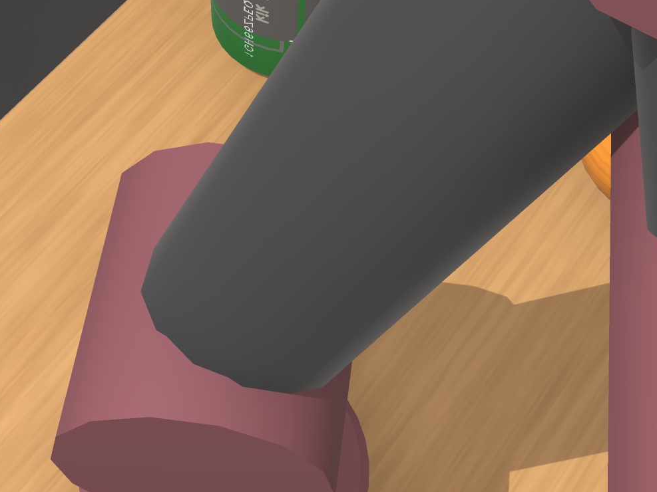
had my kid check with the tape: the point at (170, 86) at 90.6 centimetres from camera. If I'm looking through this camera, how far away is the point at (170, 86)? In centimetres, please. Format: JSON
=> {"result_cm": 90.6}
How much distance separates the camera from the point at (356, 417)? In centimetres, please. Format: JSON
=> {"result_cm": 73.9}
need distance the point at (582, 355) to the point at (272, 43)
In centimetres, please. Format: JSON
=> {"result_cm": 29}
